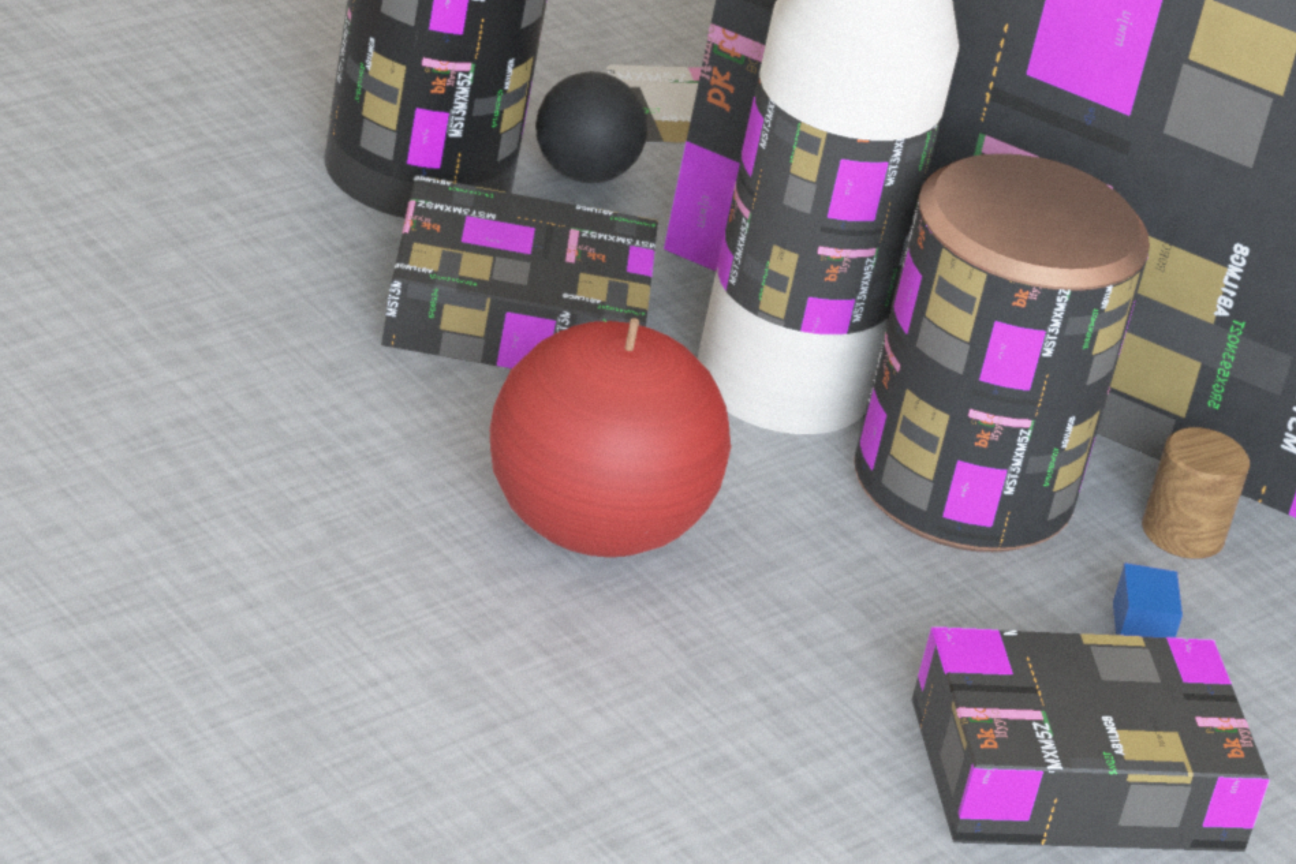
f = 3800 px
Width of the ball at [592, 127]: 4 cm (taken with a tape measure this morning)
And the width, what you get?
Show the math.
Real span ≈ 4.0 cm, as given
So the width is 4.0 cm.
